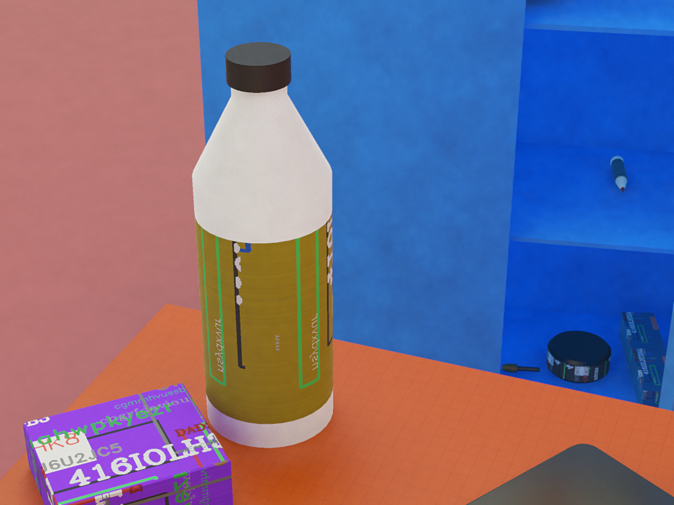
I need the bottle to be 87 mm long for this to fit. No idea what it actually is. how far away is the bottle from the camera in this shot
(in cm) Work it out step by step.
Actual size ≈ 20.5 cm
Edges: (259, 42), (267, 447)
Size in pixels = √((267 − 259)² + (447 − 42)²) = 405 px
Focal length ≈ 1320 px
Depth = focal length × actual size ÷ size in pixels = 1320 × 20.5 ÷ 405 = 66.8 cm
